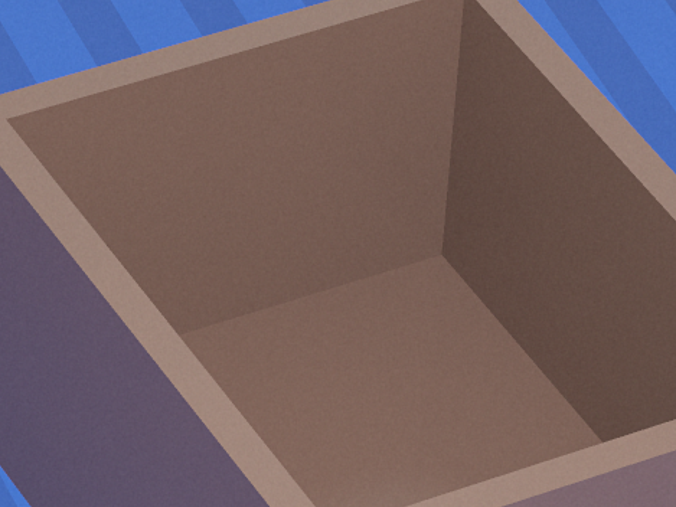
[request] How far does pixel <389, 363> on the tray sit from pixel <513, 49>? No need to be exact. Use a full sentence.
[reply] Between pixel <389, 363> on the tray and pixel <513, 49>, the distance is 5 centimetres.
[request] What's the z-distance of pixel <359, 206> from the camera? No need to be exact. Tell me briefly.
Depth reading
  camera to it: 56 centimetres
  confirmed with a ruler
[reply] The camera sees pixel <359, 206> at a depth of 56 centimetres.
